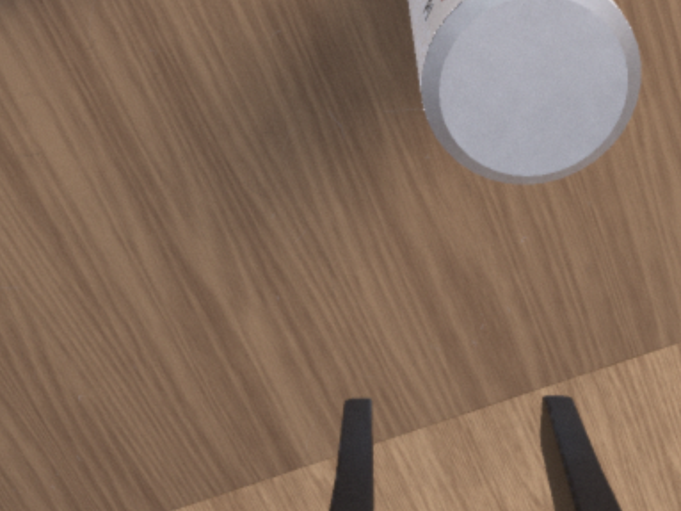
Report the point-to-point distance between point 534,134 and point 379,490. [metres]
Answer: 1.057 m.
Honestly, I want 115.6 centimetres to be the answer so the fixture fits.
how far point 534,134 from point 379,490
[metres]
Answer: 1.057 m.
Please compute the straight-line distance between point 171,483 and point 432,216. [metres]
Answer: 0.167 m.
